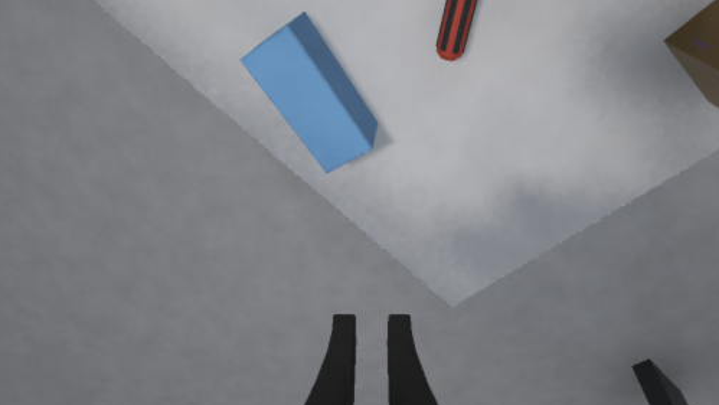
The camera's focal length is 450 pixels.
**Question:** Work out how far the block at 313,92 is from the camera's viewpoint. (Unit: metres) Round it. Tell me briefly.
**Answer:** I'd say 0.24m.

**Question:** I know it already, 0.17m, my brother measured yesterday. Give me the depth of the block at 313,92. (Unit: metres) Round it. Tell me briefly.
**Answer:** The depth is 0.17m.

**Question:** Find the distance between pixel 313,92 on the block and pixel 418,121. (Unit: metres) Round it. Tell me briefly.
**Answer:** Straight line: 0.05m.

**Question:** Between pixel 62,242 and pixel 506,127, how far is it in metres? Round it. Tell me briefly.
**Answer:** It comes to 1.09m.

